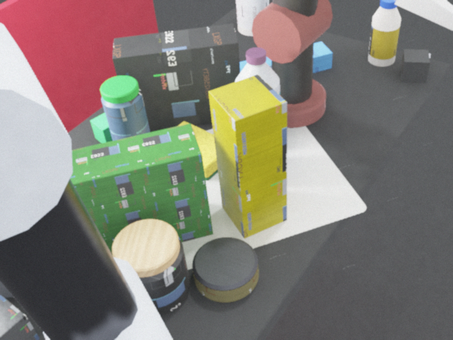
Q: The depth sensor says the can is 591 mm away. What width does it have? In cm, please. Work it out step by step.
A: Distance from the camera ~ 59.1 cm, as given
Endpoints: (193, 272), (258, 267)
Size in pixels = sqrt((258 - 193)**2 + (272 - 267)**2) = 65 px
Focal length ~ 550 px
Physical size = distance from the camera * size in pixels / focal length = 59.1 * 65 / 550 = 7.0 cm
